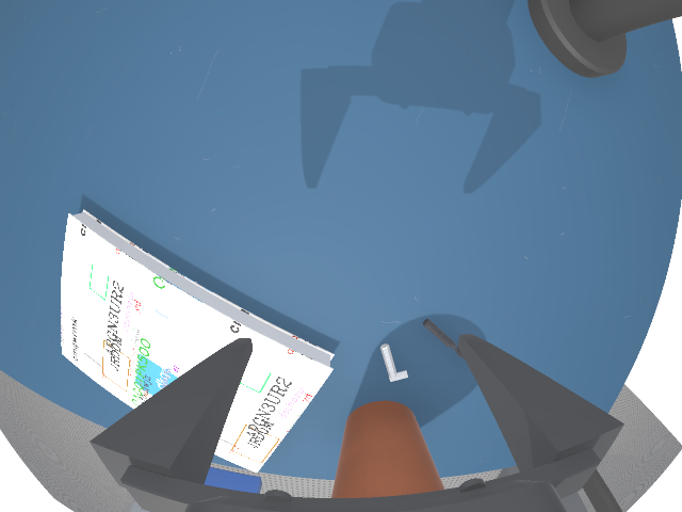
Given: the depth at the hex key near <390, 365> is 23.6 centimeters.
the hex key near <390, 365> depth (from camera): 23.6 centimeters
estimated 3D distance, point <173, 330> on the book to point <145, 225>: 8.8 centimeters
